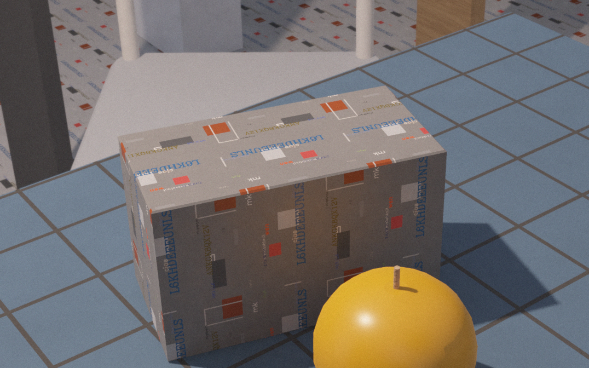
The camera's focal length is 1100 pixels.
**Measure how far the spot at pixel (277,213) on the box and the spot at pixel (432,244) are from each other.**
85 millimeters

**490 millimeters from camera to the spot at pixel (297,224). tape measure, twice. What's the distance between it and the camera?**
490 millimeters

